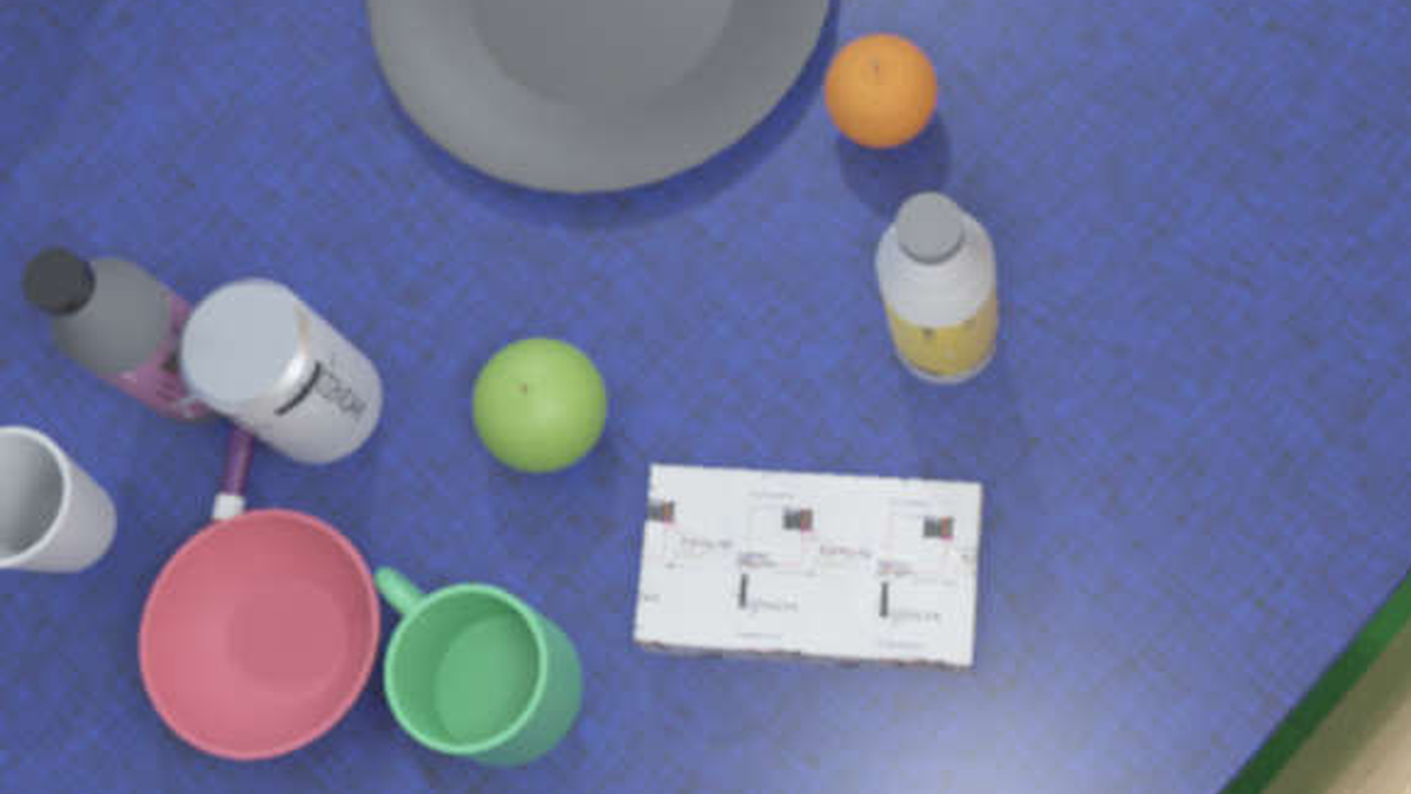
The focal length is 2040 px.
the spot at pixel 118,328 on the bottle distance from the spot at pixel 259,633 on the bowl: 7.3 inches
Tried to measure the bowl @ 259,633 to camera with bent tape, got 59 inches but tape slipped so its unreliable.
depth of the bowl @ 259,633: 41.4 inches
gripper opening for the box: 3.6 inches
